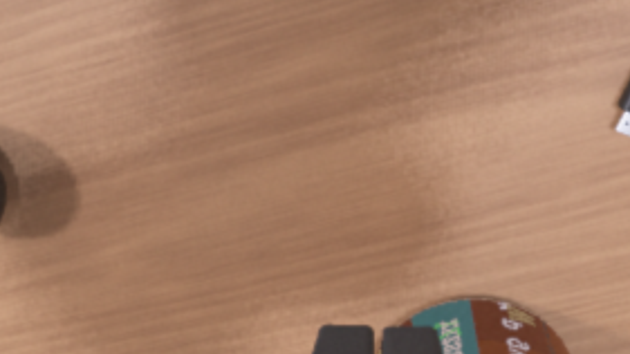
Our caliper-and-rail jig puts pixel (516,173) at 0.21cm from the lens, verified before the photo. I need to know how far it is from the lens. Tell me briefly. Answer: It looks closer to 24.1cm, so I'd double-check that 0.21cm.
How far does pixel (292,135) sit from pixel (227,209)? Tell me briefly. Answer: 3.5cm or so.
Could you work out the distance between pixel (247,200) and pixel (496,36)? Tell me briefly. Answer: Somewhere around 9.6cm.
